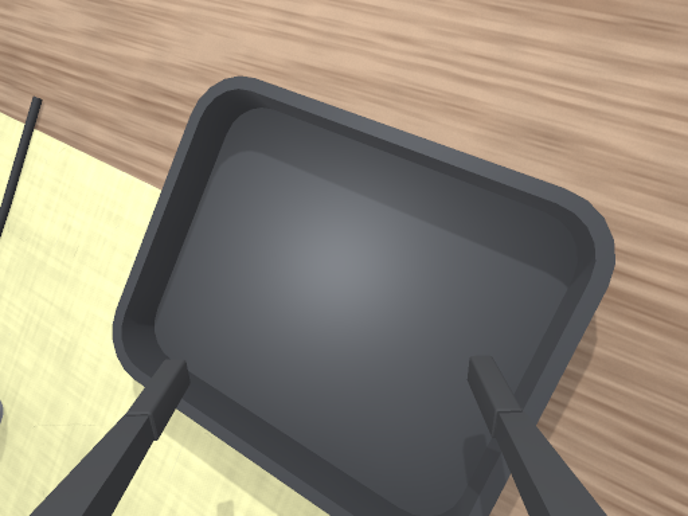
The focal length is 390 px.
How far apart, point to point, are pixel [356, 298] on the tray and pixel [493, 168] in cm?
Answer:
8.6 centimeters
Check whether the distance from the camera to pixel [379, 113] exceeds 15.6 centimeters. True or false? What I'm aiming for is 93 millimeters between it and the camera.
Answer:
true
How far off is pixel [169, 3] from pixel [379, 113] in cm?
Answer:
15.4 centimeters
